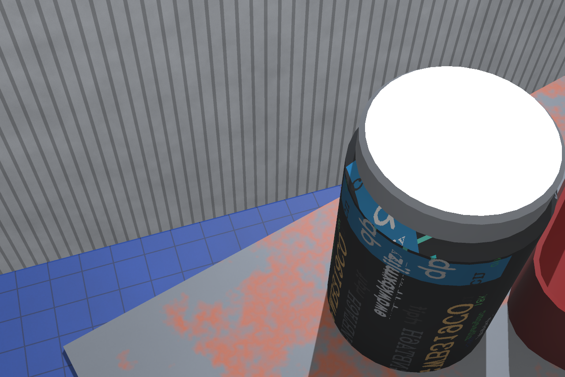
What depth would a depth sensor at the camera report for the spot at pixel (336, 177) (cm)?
Roughly 103.2 cm.
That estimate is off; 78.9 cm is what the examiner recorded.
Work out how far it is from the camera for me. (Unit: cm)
78.9 cm.
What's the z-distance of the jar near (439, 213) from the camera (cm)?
Roughly 16.8 cm.
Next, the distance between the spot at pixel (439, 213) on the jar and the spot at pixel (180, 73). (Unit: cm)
Roughly 45.1 cm.
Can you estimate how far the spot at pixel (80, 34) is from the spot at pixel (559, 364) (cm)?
Roughly 41.6 cm.
